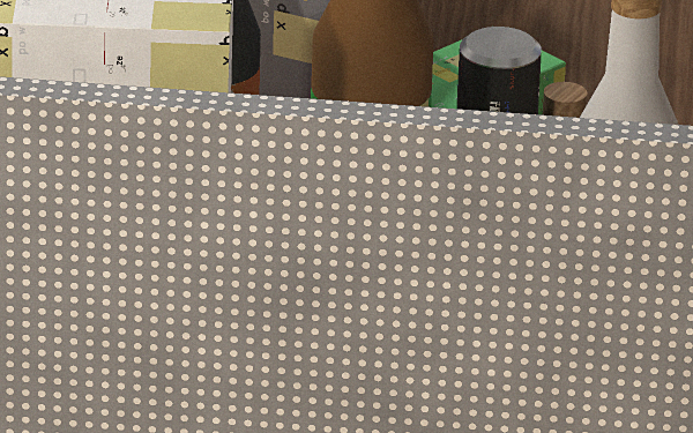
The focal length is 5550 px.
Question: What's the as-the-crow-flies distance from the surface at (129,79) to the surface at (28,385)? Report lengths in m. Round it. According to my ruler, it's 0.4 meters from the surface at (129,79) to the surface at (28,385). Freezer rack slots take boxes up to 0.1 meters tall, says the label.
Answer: 0.4 meters.

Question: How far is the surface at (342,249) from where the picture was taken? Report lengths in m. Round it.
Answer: 3.3 meters.

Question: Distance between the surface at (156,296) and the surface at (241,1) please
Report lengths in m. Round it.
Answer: 0.7 meters.

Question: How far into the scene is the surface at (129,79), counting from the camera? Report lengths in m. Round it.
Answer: 3.7 meters.

